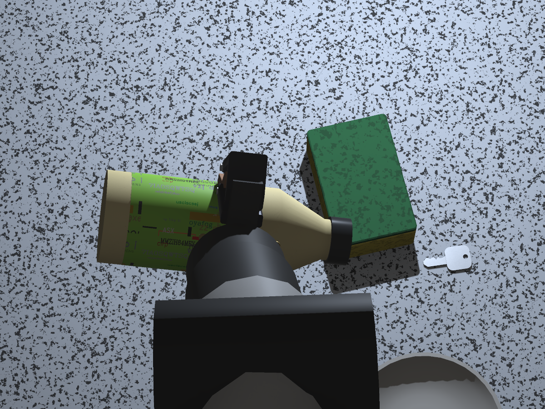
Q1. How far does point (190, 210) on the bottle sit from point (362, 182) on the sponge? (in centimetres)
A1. 38.7

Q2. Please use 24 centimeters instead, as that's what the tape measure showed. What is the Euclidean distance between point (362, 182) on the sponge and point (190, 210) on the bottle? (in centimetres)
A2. 24

